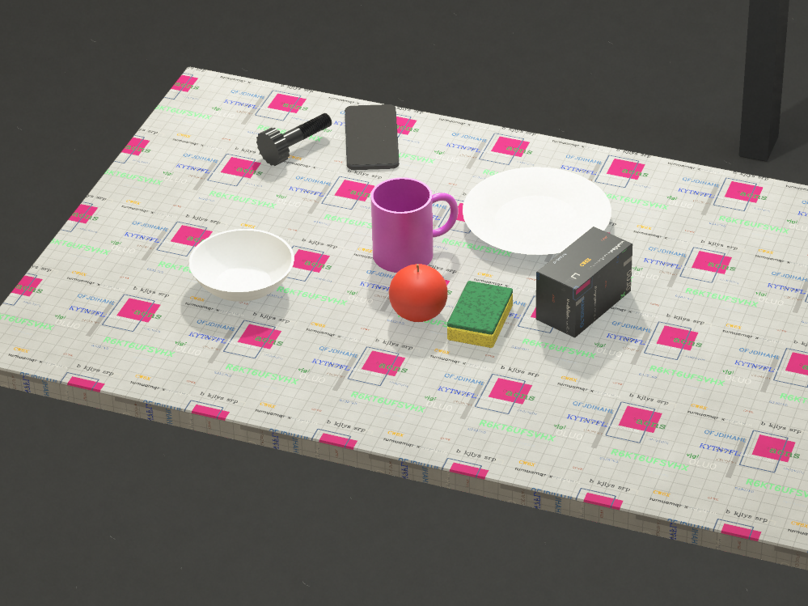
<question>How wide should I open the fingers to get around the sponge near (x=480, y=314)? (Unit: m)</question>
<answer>0.06 metres</answer>
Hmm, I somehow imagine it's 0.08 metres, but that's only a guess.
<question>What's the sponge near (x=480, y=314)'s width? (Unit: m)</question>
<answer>0.06 metres</answer>
